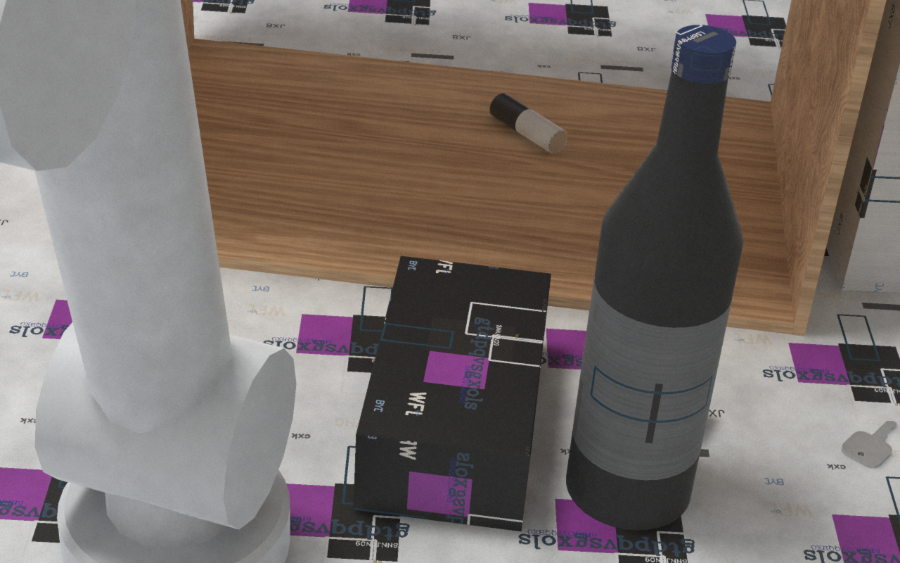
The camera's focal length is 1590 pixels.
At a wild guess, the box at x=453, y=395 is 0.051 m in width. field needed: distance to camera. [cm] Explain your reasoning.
Actual size ≈ 9.8 cm
Edges: (369, 382), (536, 402)
Size in pixels = sqrt((536 - 369)^2 + (402 - 382)^2) = 168 px
Distance from the camera = focal length * actual size / size in pixels = 1590 * 9.8 / 168 = 92.8 cm
